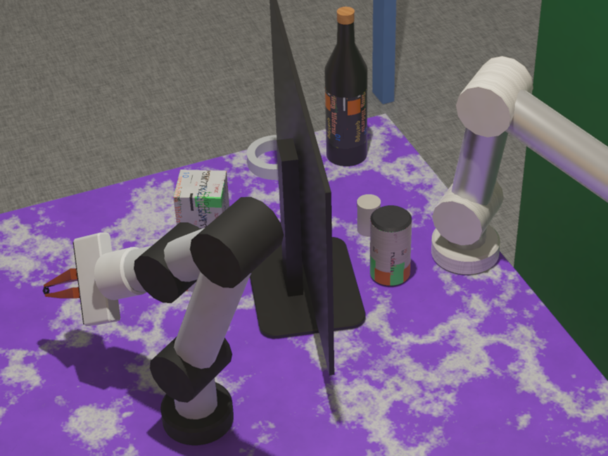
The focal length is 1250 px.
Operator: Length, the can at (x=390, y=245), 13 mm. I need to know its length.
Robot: Roughly 13 centimeters. The 13 mm figure must have the wrong number or unit.
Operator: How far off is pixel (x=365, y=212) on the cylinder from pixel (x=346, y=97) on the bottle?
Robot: About 22 centimeters, straight-line.
